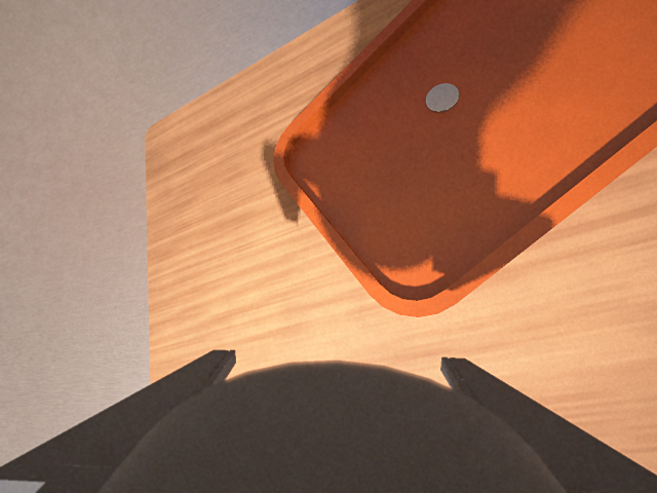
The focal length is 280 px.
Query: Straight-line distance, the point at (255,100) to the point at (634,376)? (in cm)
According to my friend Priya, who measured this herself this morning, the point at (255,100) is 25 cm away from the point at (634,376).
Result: 25 cm
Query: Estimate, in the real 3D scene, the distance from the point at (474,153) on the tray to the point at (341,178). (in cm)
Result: 7 cm
